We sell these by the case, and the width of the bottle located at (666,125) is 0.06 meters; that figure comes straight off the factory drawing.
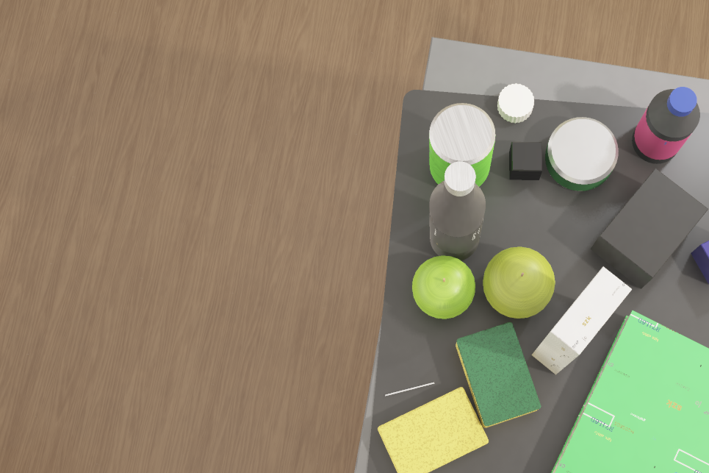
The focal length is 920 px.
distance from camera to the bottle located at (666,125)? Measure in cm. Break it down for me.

Real size = 6.0 cm (as stated)
Edge pixels: (646, 110), (687, 138)
Apparent size = sqrt((687 - 646)**2 + (138 - 110)**2) = 50 px
Distance = focal length * real size / apparent size = 920 * 6.0 / 50 = 110.4 cm
